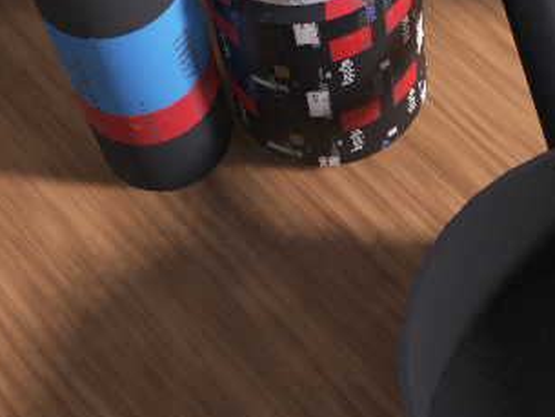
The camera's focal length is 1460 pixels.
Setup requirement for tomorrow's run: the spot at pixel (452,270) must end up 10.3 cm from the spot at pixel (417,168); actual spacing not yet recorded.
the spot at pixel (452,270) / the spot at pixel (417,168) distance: 10.8 cm.
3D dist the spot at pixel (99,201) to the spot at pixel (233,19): 12.8 cm.
